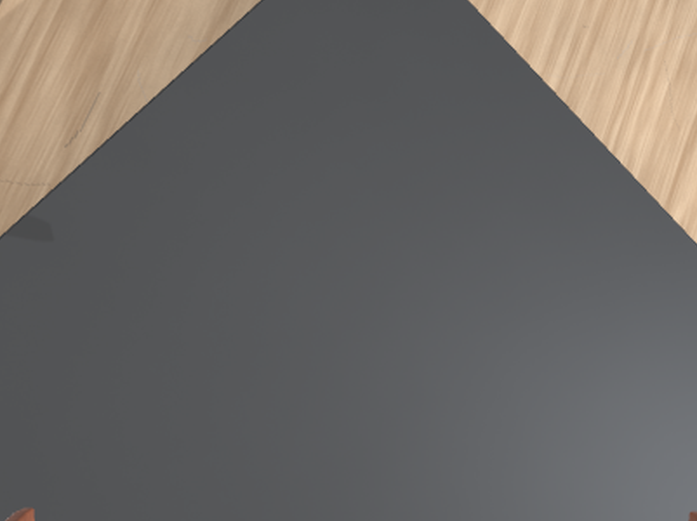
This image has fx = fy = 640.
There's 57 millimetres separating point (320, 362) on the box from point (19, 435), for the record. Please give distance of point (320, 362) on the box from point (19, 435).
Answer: Straight line: 57 millimetres.
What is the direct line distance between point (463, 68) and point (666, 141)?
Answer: 84 millimetres
